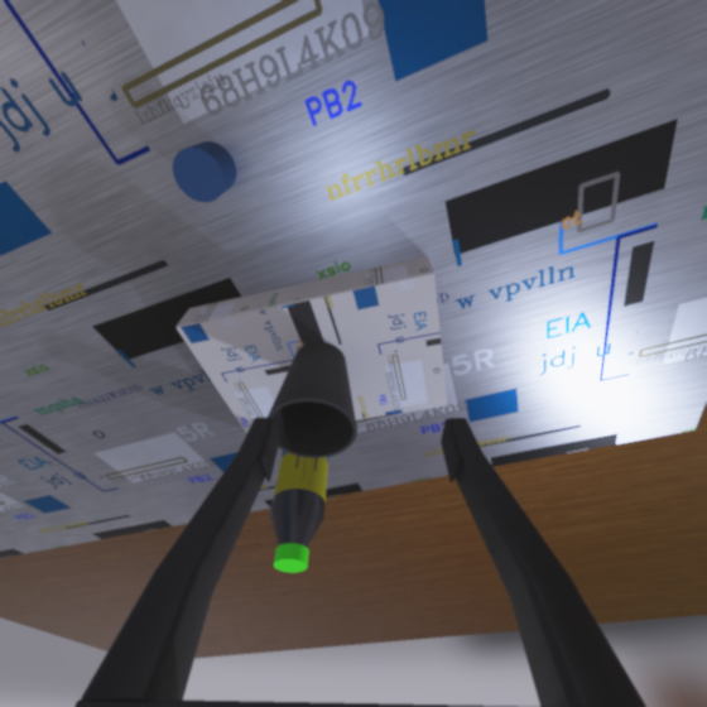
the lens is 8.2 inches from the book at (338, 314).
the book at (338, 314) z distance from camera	8.2 inches
